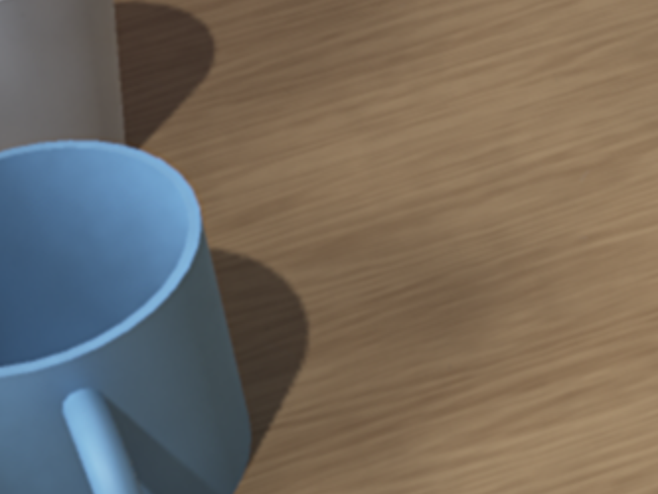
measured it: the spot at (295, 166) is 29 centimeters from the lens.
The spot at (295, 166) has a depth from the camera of 29 centimeters.
